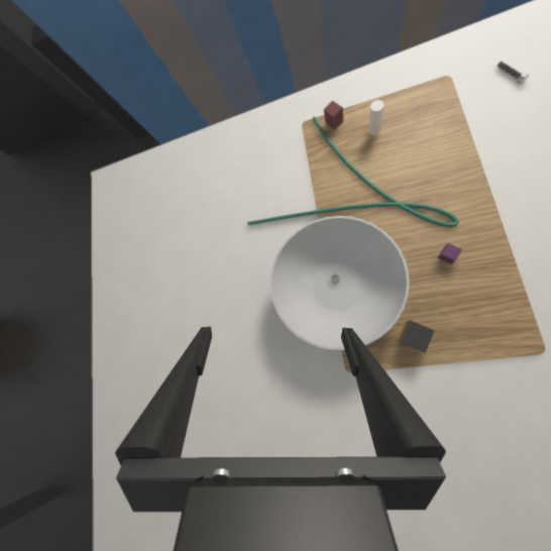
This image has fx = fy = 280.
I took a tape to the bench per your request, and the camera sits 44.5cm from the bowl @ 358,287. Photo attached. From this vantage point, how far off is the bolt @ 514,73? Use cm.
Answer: Roughly 44.2cm
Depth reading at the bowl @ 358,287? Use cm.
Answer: 44.5cm
